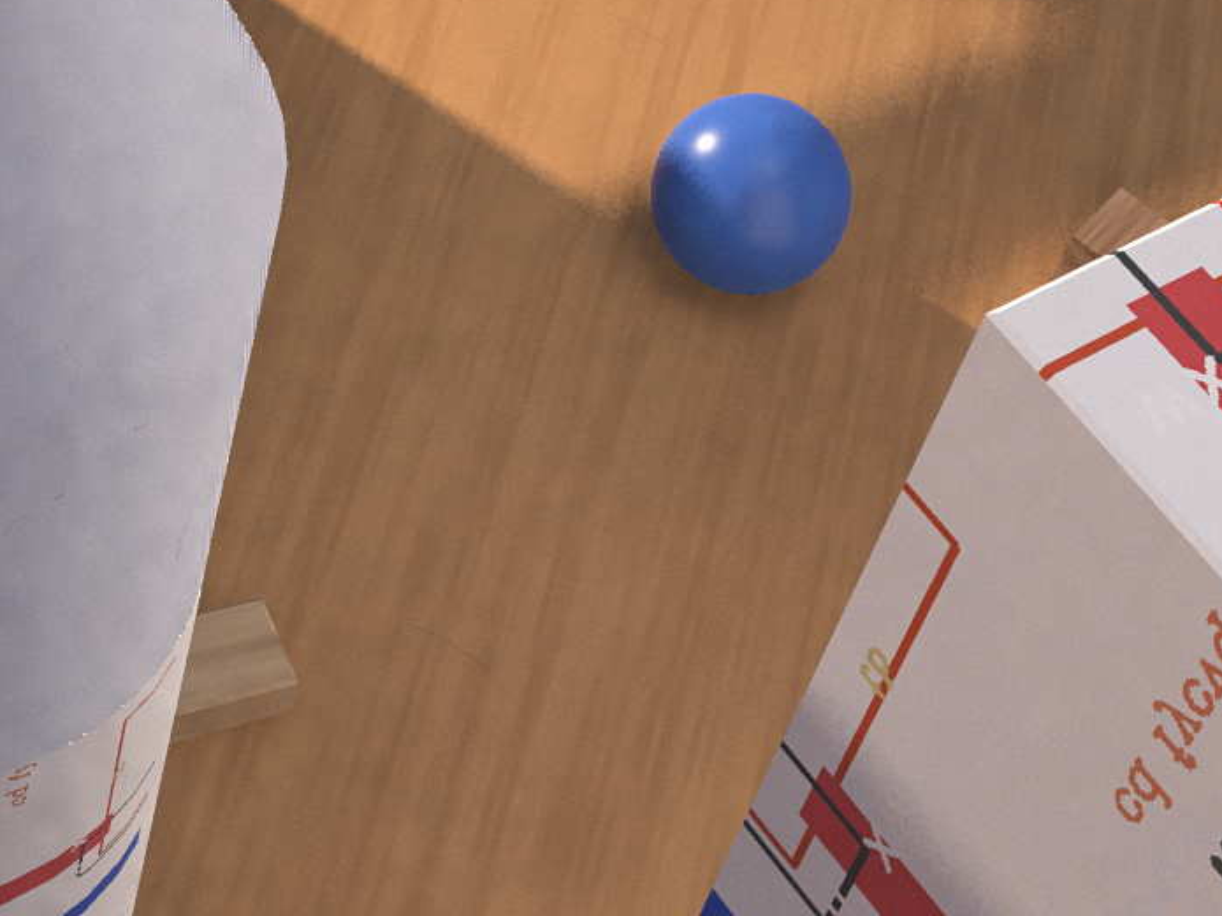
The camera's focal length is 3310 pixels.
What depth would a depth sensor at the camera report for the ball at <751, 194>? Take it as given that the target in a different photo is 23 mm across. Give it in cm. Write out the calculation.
Real size ≈ 4.2 cm
Opposite edges: (651, 194), (850, 194)
Size in the image = 850 − 651 = 199 px
Depth = focal length × real size ÷ size in the image = 3310 × 4.2 ÷ 199 = 69.9 cm
